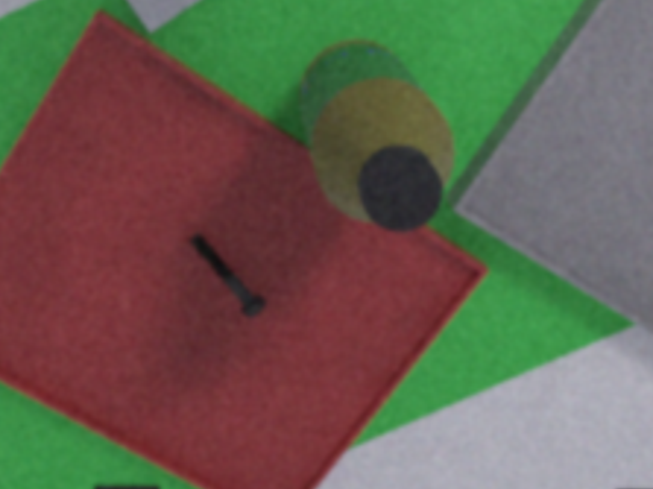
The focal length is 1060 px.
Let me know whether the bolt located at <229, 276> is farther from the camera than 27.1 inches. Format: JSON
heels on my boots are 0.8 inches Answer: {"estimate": false}
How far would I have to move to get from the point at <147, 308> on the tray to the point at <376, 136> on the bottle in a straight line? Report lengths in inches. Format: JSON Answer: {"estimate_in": 8.5}
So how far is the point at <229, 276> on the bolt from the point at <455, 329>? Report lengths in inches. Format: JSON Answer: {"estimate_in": 5.2}
